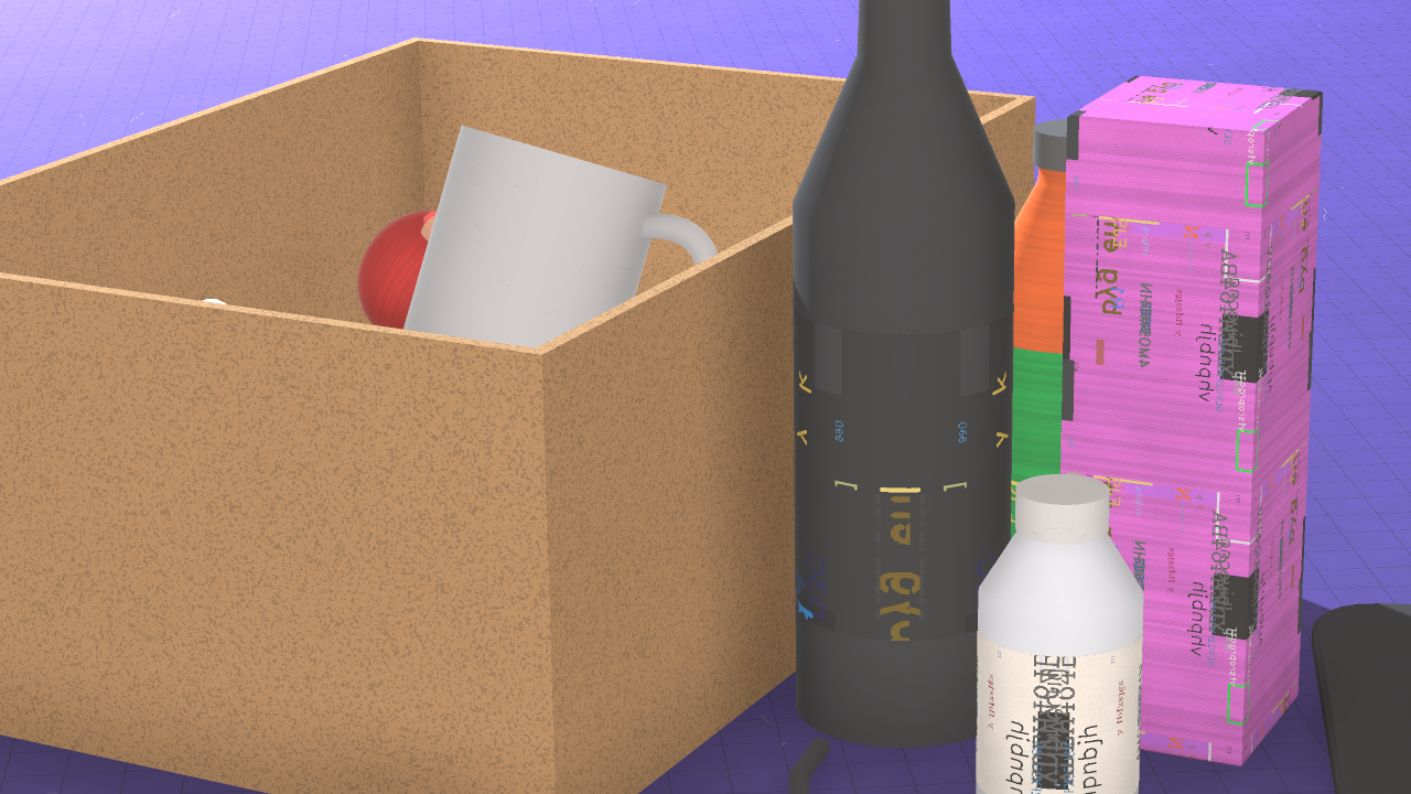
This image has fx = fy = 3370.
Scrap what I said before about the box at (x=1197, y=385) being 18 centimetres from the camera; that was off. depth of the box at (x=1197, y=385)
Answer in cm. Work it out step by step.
Real span ≈ 23.1 cm
Edge pixels: (1168, 754), (1196, 81)
Span in pixels = √((1196 − 1168)² + (754 − 81)²) = 674 px
Distance from the camera = focal length × real span / span in pixels = 3370 × 23.1 / 674 = 115.5 cm
